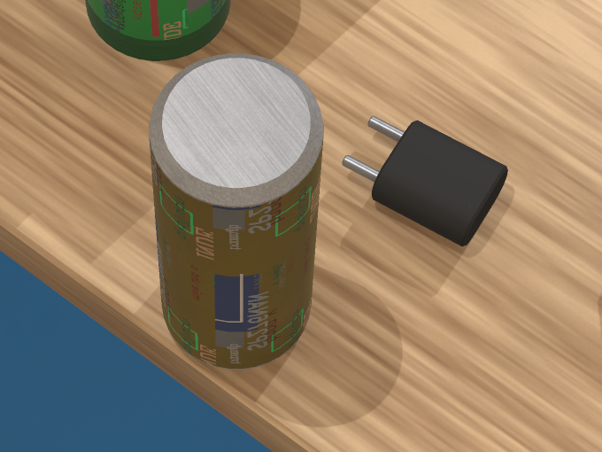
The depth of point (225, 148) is 66 centimetres.
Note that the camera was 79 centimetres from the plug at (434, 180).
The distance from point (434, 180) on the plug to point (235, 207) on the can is 15 centimetres.
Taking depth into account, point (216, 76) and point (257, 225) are 5 centimetres apart.
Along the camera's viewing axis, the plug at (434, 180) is 79 centimetres out.
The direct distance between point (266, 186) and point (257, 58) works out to 4 centimetres.
